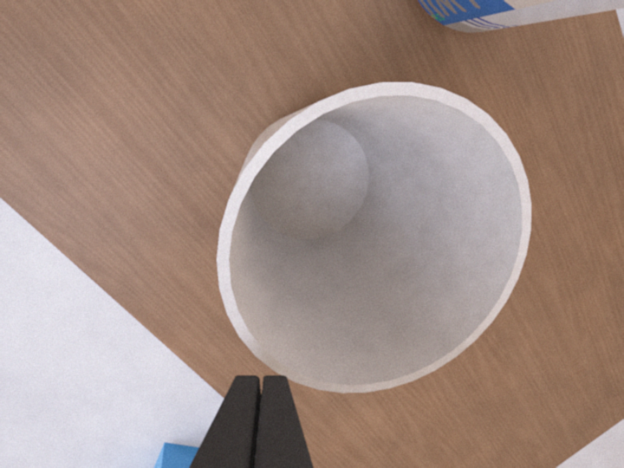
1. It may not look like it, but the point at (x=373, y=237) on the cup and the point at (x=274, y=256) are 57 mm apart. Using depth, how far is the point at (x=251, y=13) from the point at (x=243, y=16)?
~5 mm
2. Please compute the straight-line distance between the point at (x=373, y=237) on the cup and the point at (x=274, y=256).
57 mm
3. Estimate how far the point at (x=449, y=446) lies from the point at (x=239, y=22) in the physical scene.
~354 mm
